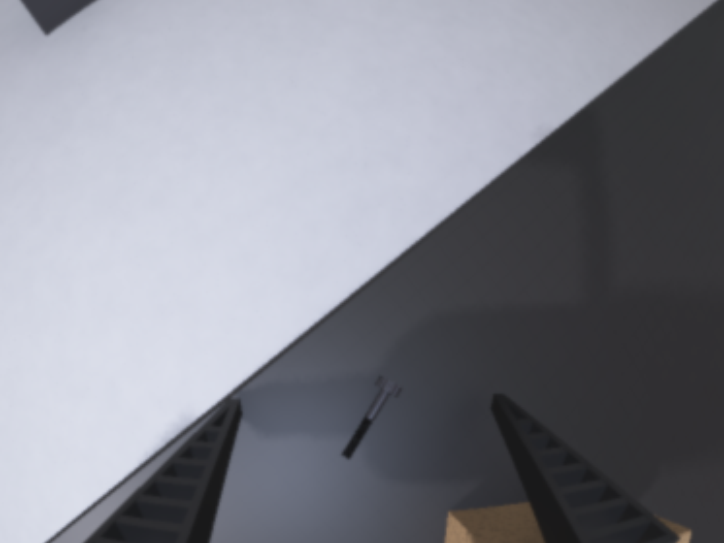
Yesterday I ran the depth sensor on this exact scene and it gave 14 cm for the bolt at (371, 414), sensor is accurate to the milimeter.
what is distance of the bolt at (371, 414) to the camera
14 cm

